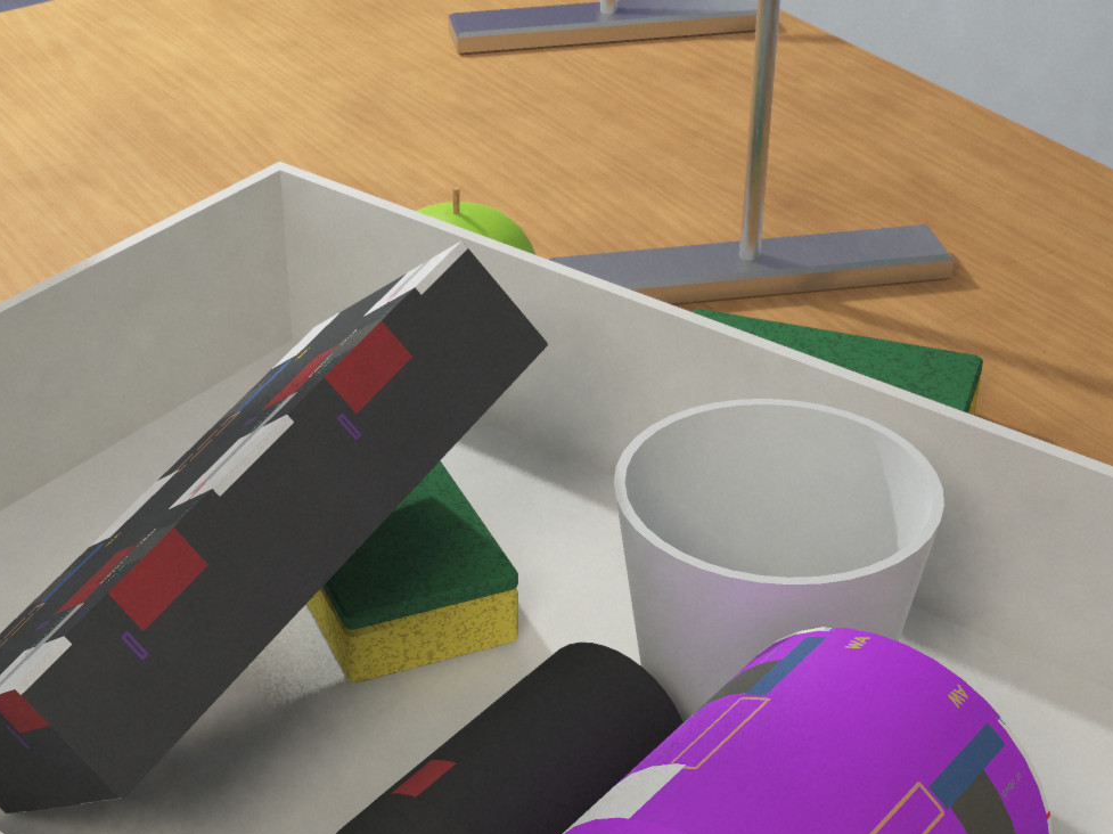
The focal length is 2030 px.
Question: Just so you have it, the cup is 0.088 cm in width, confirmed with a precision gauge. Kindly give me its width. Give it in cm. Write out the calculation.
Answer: 0.088 cm can't be right, so I'll go by the picture.
Depth ~ 54.8 cm
Endpoints: (629, 586), (934, 471)
Size in pixels = sqrt((934 - 629)**2 + (586 - 471)**2) = 326 px
Physical size = depth * size in pixels / focal length = 54.8 * 326 / 2030 = 8.8 cm
